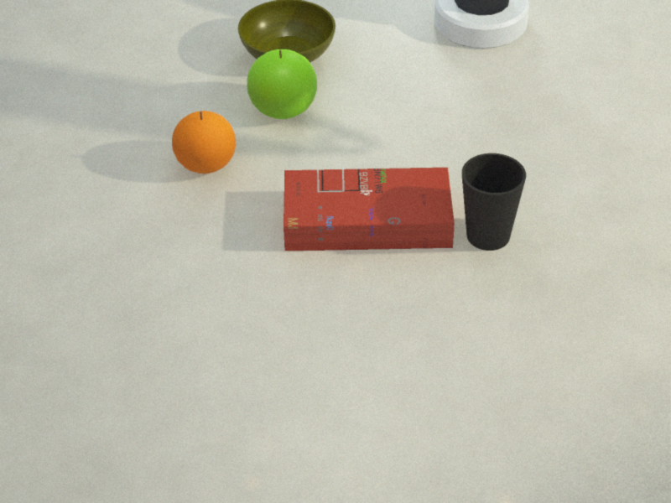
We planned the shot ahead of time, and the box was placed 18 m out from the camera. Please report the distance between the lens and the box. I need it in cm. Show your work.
18 m can't be right, so I'll go by the picture.
Actual size ≈ 17.8 cm
Endpoints: (284, 210), (452, 207)
Apparent size = √((452 − 284)² + (210 − 207)²) = 168 px
Focal length ≈ 1360 px
Depth = focal length × actual size ÷ apparent size = 1360 × 17.8 ÷ 168 = 144.1 cm
